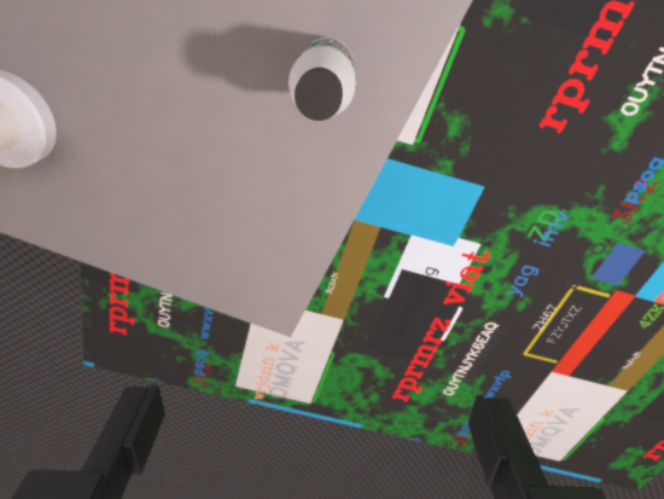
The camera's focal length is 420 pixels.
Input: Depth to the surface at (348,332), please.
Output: 53.4cm
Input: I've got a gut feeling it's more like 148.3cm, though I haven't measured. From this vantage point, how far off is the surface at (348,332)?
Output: 53.4cm
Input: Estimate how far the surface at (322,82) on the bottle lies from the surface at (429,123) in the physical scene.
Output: 17.2cm
